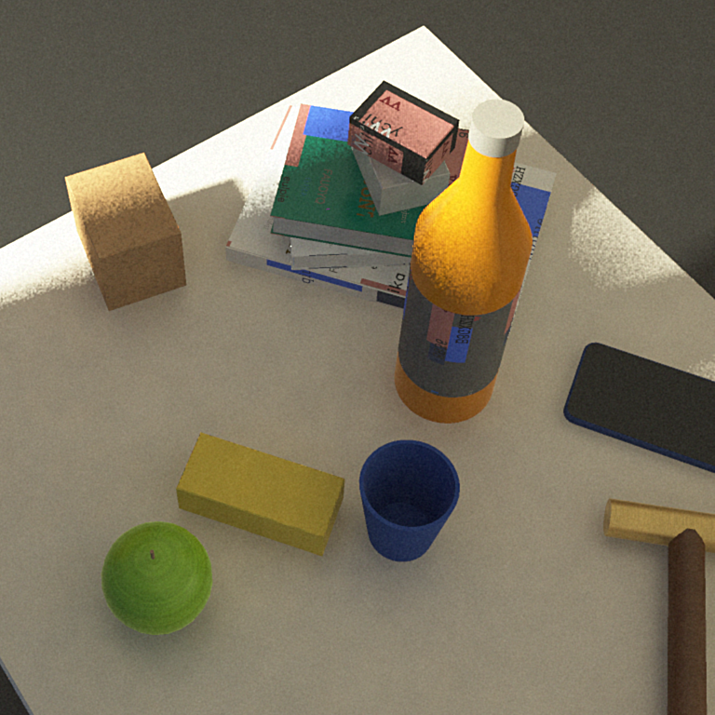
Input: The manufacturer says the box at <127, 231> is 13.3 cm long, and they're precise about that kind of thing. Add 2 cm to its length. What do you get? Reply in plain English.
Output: That would be 15.3 cm.
